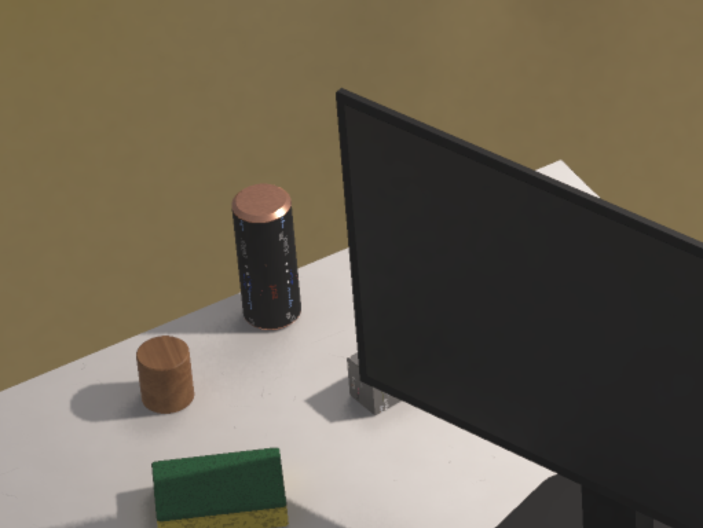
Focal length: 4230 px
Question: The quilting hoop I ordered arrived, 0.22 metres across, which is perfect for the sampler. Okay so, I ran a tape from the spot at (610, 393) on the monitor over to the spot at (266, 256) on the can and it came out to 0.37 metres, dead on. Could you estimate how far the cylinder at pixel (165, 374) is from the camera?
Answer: 2.91 metres

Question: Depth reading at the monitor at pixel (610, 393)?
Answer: 2.66 metres

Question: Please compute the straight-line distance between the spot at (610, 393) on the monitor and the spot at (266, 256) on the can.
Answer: 0.37 metres

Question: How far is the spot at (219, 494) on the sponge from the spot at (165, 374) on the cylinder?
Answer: 0.12 metres

